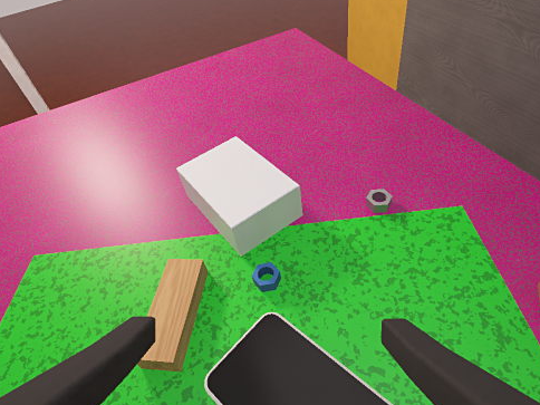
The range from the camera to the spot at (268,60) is 55.8 cm.
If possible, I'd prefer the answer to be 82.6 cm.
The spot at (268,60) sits 55.8 cm from the camera.
